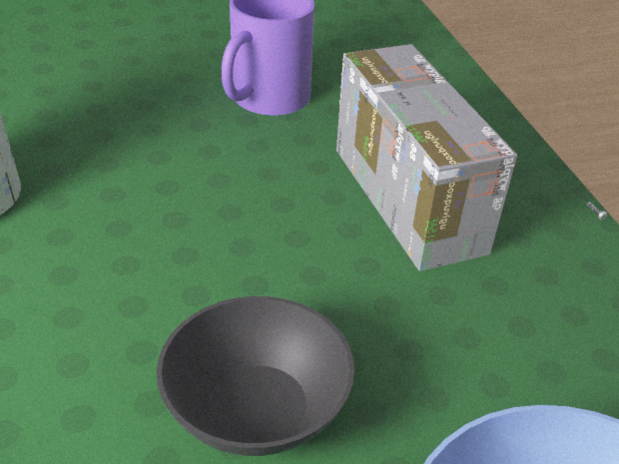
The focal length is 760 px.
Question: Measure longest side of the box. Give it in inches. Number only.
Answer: 7.7

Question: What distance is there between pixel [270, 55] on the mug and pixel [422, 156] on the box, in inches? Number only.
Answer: 8.9

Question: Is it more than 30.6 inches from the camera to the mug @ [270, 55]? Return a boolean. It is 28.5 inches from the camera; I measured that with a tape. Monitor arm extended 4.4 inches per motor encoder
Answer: False.

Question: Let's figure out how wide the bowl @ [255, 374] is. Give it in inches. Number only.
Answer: 4.8

